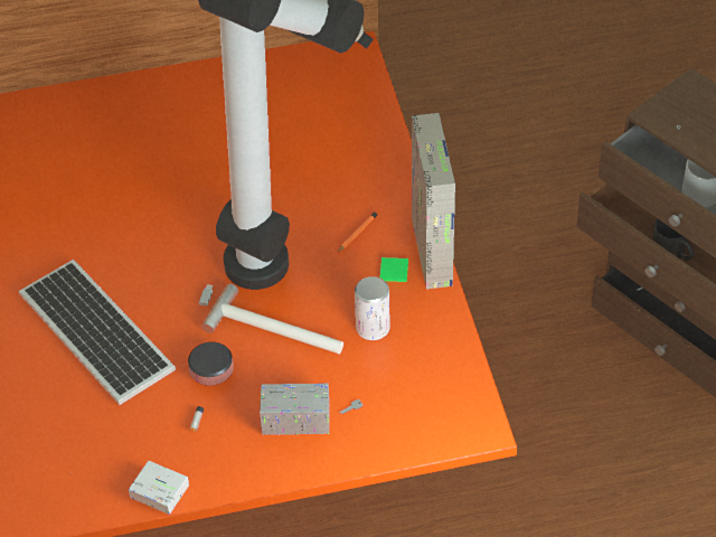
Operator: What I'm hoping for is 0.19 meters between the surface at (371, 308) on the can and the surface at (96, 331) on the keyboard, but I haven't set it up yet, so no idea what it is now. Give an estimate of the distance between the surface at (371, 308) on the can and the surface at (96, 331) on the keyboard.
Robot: It's about 0.55 meters.
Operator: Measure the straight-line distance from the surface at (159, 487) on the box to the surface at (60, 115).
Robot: I get 1.04 meters.
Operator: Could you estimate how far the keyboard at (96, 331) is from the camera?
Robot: The keyboard at (96, 331) sits about 3.32 meters away.
